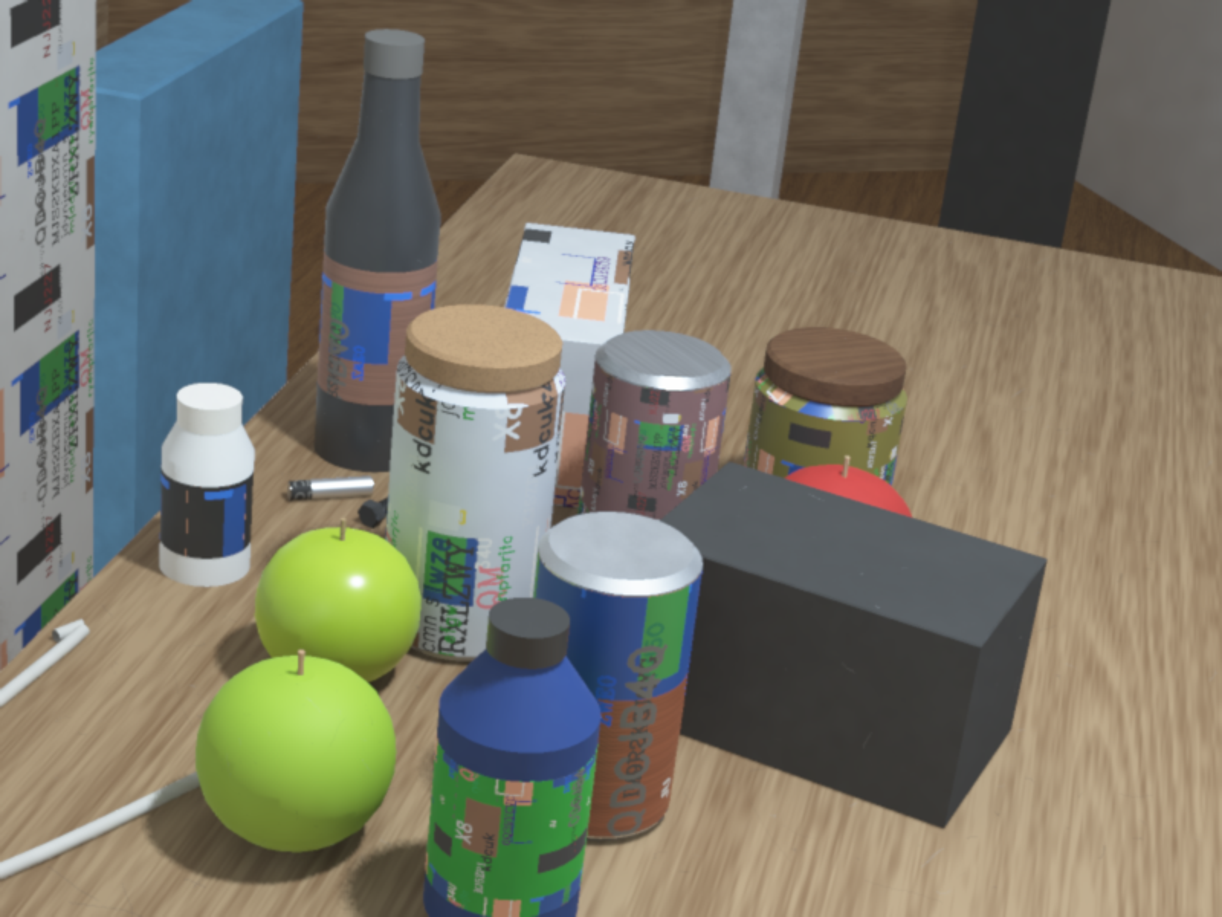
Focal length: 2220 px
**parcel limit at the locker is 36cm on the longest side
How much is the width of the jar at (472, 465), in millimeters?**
74

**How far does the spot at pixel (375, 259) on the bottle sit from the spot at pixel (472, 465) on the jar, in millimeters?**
205

